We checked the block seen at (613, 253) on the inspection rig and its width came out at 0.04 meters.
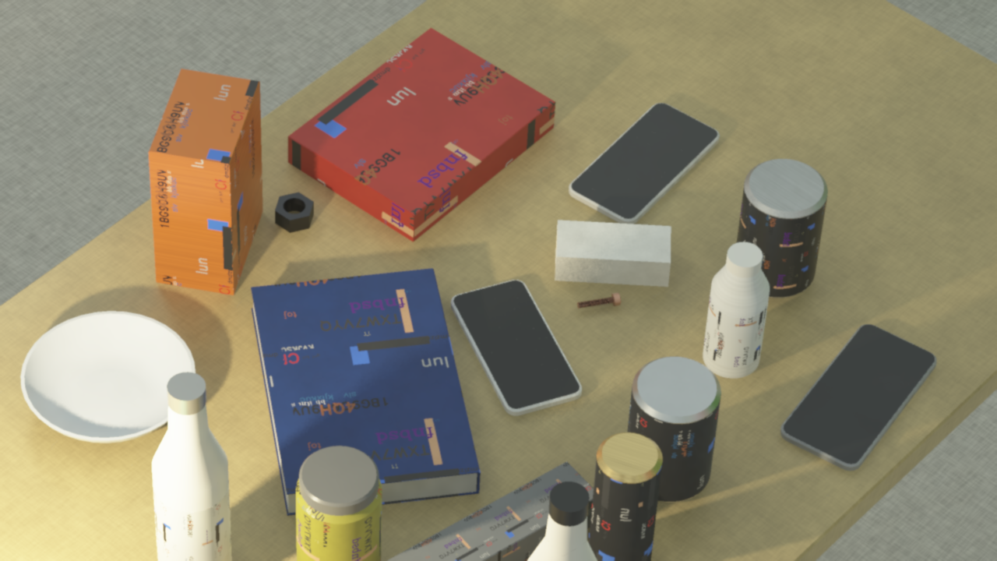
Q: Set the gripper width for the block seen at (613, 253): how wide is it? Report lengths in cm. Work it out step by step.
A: Actual size = 4.0 cm, as given
There's nothing to calculate: the width is 4.0 cm.
